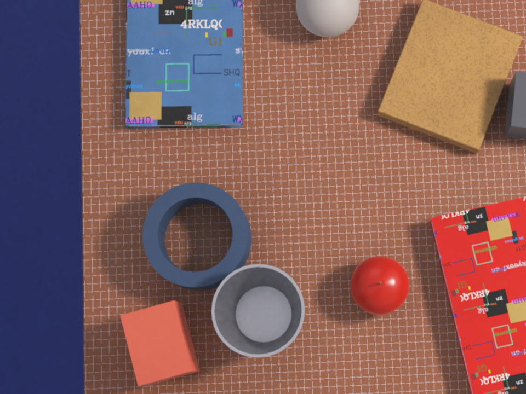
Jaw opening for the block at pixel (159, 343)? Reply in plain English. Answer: Around 0.06 metres, I'd say.
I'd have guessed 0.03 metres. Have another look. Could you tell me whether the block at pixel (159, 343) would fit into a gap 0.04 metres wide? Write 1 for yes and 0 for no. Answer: 0
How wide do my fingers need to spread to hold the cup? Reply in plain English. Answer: The cup: about 0.09 metres.
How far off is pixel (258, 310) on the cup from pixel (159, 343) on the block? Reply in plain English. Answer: Looks like 0.11 metres.
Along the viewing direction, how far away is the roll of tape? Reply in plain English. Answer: 1.28 metres.
